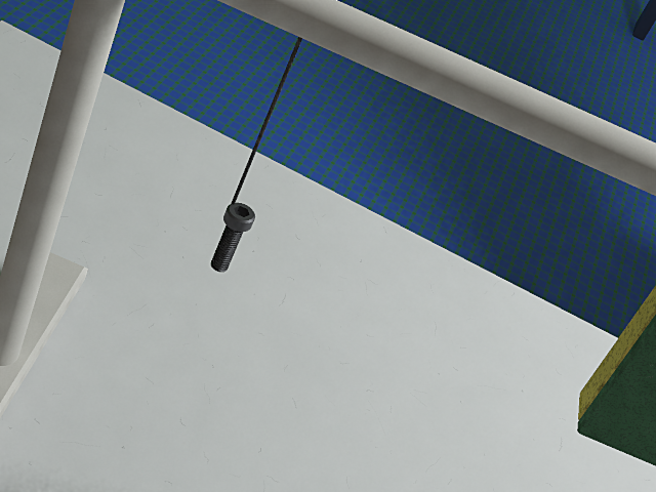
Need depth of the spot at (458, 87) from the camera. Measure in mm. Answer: roughly 461 millimetres
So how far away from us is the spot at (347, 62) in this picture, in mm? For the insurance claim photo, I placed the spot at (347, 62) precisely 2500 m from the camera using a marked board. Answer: I think there's been a mix-up: it looks like 2546 millimetres, not 2500 m.
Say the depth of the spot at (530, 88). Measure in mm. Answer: roughly 466 millimetres
